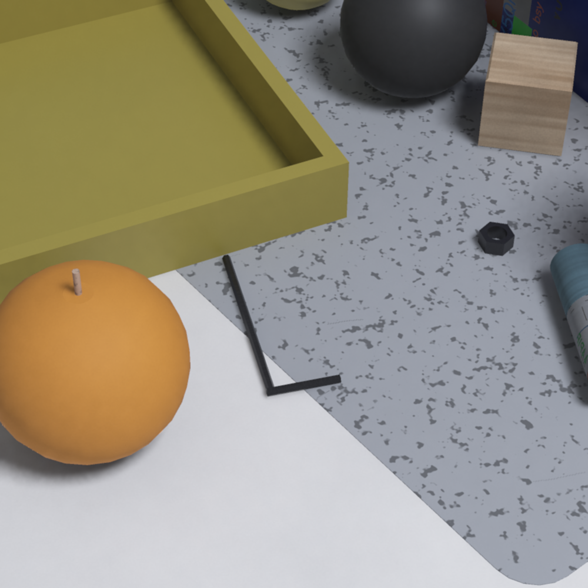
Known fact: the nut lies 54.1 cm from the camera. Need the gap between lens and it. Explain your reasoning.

Distance ≈ 54.1 cm (as stated)
So the depth is 54.1 cm.
